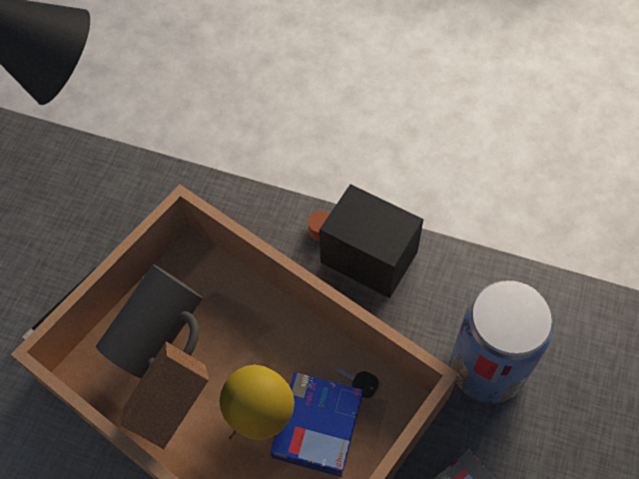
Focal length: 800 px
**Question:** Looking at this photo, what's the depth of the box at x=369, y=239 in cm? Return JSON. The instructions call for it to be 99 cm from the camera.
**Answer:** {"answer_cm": 87.8}

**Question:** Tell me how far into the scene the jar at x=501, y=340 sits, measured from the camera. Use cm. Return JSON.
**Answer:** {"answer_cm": 75.3}

